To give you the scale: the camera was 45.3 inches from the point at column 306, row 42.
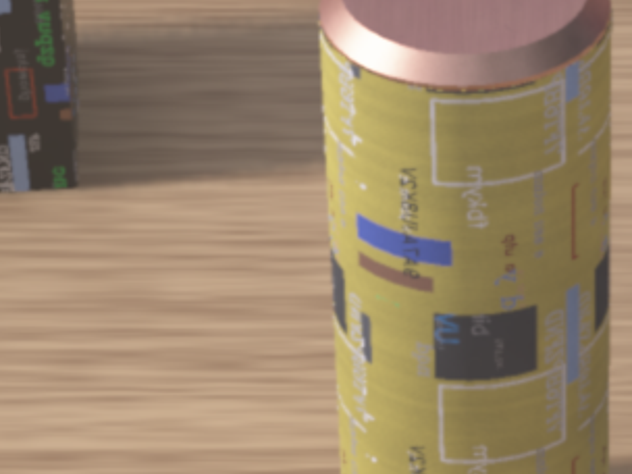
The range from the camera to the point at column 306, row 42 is 45.3 inches.
